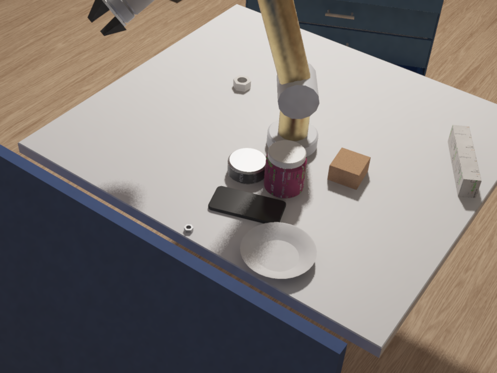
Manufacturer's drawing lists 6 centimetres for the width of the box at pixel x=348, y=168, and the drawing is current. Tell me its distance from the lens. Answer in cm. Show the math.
Physical span = 6.0 cm, as given
Edge pixels: (331, 162), (365, 174)
Span in pixels = sqrt((365 - 331)^2 + (174 - 162)^2) = 36 px
Focal length: about 720 px
Depth = focal length * physical span / span in pixels = 720 * 6.0 / 36 = 120.0 cm
